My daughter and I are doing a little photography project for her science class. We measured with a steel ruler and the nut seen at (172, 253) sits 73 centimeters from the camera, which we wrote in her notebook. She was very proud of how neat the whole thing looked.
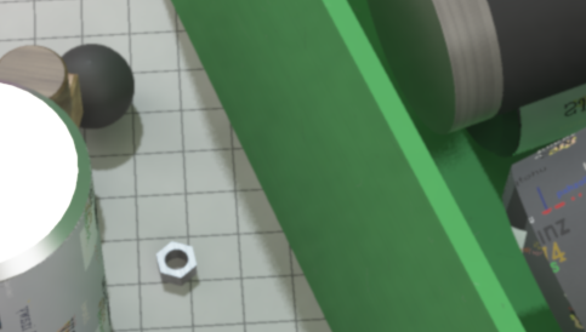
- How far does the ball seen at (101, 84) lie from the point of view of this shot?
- 73.7 centimeters.
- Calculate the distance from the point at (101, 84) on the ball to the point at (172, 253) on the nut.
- 6.6 centimeters.
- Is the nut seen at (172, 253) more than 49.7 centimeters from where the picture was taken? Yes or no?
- Yes.
